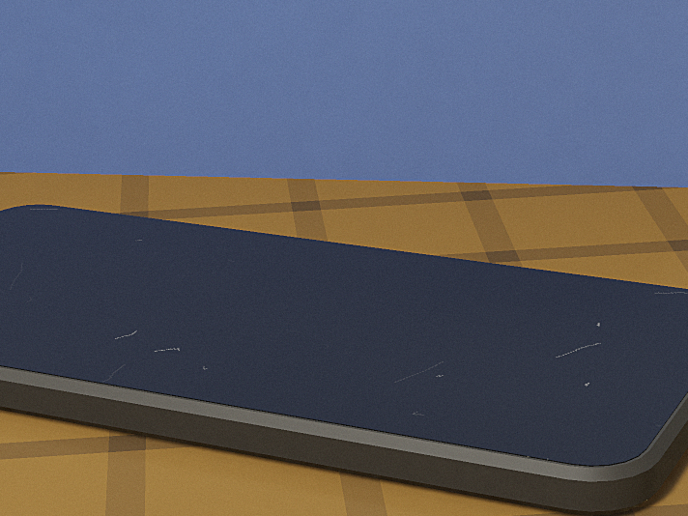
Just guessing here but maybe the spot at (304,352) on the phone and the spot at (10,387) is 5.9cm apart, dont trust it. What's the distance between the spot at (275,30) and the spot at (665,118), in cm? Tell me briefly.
About 8.6 centimeters, straight-line.
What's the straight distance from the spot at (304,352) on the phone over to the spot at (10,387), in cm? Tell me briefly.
5 centimeters or so.
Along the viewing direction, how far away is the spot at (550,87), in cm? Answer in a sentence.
It's roughly 44.8 centimeters from the lens.
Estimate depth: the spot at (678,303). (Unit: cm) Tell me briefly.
Roughly 36.9 centimeters.
